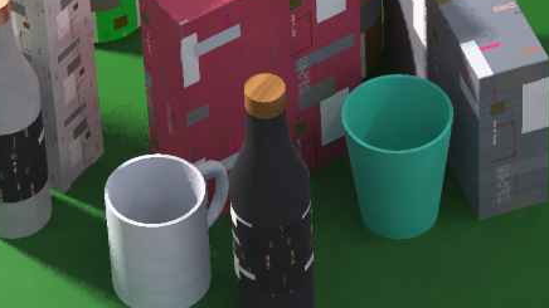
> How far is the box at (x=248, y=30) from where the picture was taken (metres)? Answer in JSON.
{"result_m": 3}
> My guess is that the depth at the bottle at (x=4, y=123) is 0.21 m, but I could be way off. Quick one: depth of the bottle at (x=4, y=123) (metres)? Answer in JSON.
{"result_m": 3.02}
